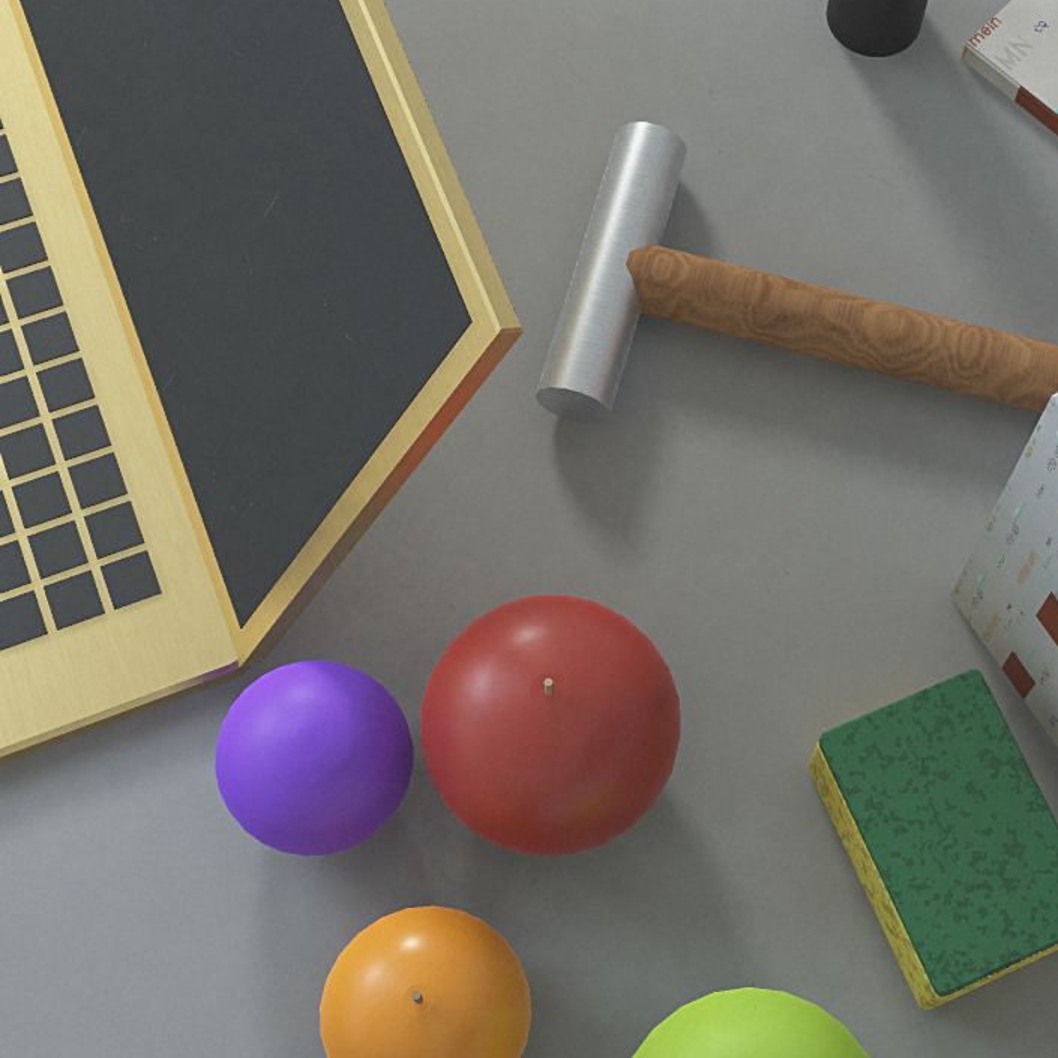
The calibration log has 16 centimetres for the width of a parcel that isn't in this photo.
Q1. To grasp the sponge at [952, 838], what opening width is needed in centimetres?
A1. about 6.4 centimetres

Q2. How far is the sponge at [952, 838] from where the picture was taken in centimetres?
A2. about 63.1 centimetres

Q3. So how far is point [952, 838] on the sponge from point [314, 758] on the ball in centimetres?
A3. about 19.7 centimetres

